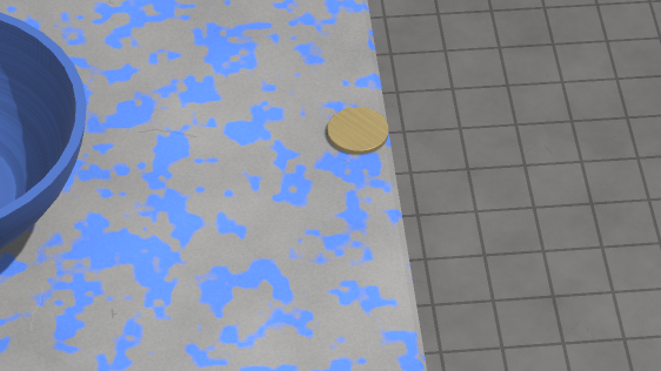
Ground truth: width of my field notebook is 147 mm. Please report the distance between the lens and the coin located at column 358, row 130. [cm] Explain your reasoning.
Physical size ≈ 1.9 cm
Edges: (327, 130), (388, 130)
Apparent size = 388 - 327 = 61 px
Focal length ≈ 2310 px
Depth = focal length × physical size / apparent size = 2310 × 1.9 / 61 = 72.0 cm
